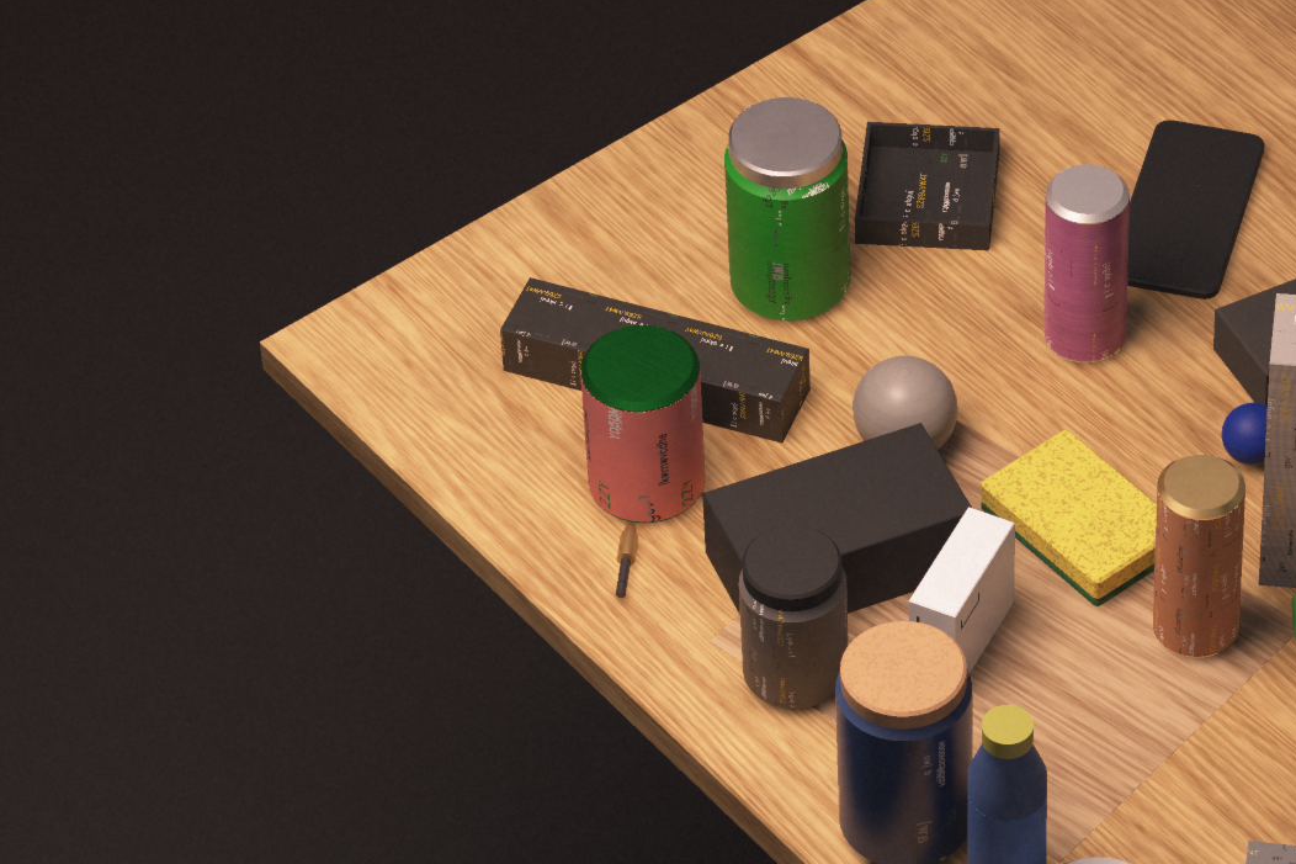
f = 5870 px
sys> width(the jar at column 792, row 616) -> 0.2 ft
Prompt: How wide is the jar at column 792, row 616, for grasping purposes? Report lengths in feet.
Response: 0.2

